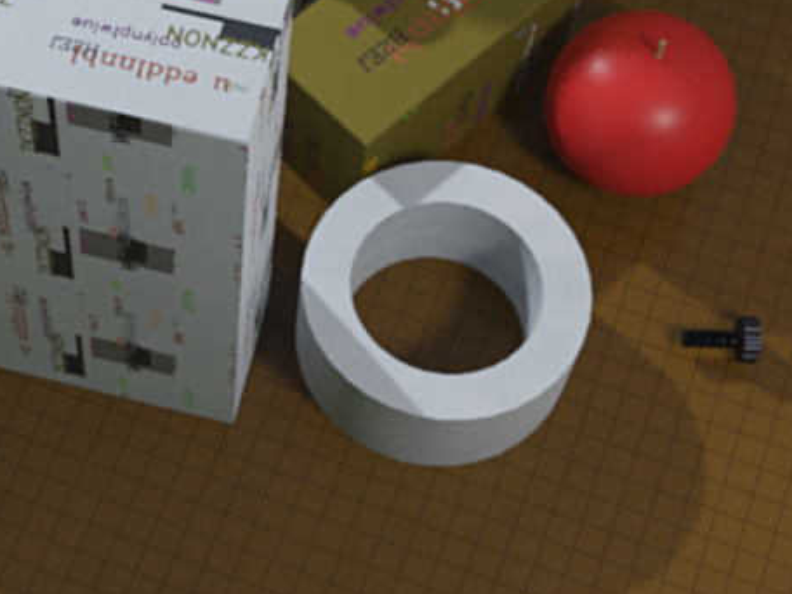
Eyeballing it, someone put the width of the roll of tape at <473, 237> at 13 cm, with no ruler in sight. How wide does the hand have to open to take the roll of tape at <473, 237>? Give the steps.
Distance from the camera ≈ 76.0 cm
Endpoints: (304, 268), (573, 358)
Span in pixels = √((573 - 304)² + (358 - 268)²) = 284 px
Focal length ≈ 1960 px
Physical span = distance from the camera × span in pixels / focal length = 76.0 × 284 / 1960 = 11.0 cm
